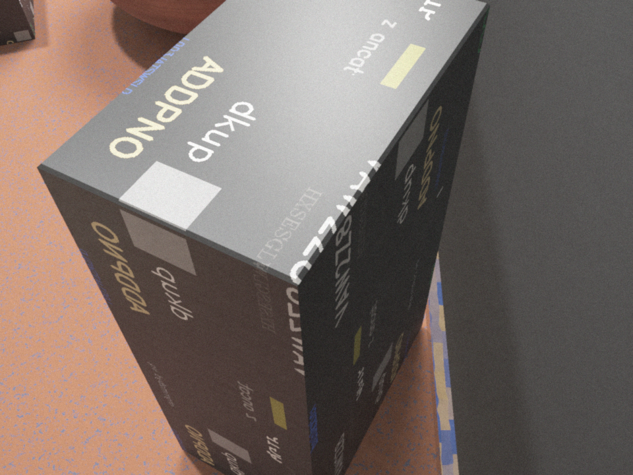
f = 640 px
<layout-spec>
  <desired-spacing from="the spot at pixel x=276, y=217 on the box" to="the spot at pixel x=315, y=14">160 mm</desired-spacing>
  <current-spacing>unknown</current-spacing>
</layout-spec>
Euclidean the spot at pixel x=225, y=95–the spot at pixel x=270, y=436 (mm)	96
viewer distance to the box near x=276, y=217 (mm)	119
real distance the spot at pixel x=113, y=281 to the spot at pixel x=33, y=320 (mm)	162
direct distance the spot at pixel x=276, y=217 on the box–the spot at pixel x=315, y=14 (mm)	66
